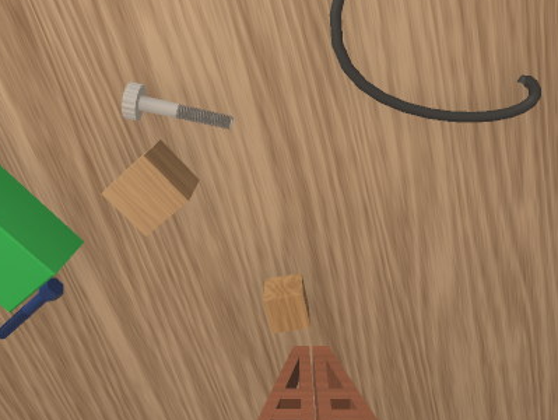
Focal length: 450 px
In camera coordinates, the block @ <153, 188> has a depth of 22.6 cm.
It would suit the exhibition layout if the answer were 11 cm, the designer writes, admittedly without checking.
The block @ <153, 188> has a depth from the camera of 22.6 cm.
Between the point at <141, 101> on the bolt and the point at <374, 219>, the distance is 14.7 cm.
